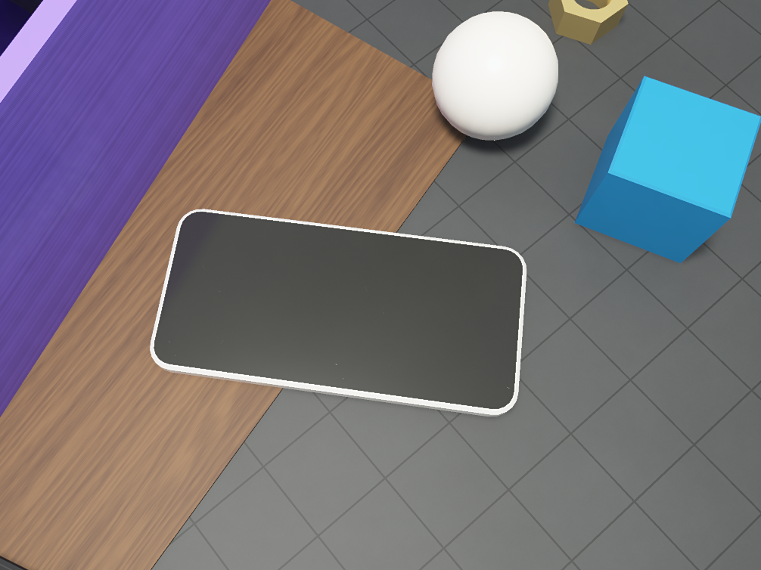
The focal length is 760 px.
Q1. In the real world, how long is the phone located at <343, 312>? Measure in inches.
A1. 6.3 inches.

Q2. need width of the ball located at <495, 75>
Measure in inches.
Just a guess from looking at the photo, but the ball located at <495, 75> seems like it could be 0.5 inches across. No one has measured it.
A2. 2.1 inches.

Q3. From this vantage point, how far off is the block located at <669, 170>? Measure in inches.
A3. 12.3 inches.

